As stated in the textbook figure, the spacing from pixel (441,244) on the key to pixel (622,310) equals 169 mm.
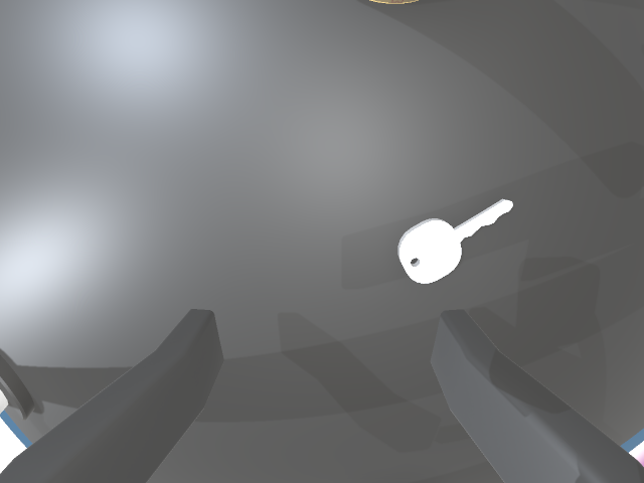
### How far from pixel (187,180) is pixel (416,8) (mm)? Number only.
113

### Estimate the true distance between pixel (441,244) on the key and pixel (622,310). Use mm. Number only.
169

